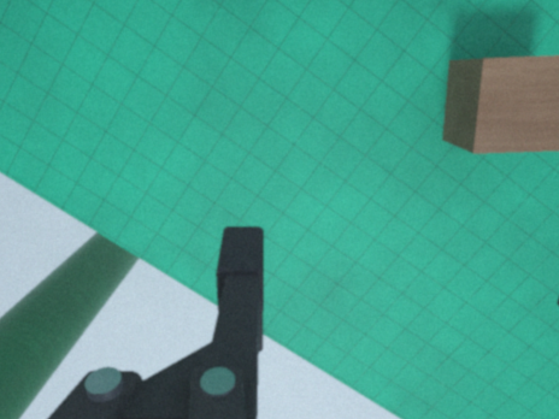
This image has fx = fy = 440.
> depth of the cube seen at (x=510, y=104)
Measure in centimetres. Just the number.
19.4
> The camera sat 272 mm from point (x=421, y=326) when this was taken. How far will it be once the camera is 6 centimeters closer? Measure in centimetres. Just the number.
21.2
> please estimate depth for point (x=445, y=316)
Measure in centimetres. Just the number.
27
